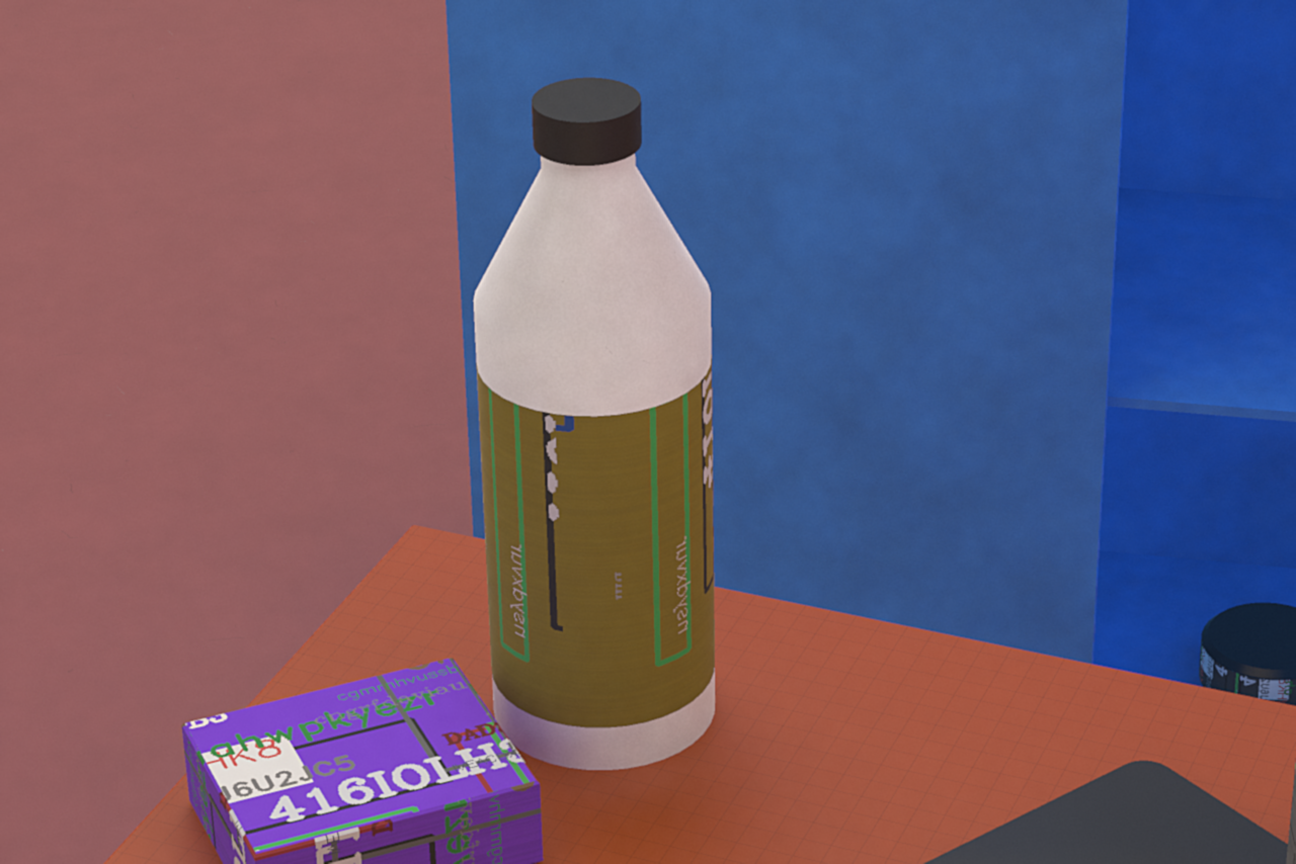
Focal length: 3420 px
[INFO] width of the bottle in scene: 6.6cm.
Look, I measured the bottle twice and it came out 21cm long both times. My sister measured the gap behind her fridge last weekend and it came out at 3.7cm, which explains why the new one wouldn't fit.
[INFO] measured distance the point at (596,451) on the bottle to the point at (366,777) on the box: 11.4cm.
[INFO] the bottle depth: 97.2cm.
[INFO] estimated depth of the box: 97.6cm.
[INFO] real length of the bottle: 21cm.
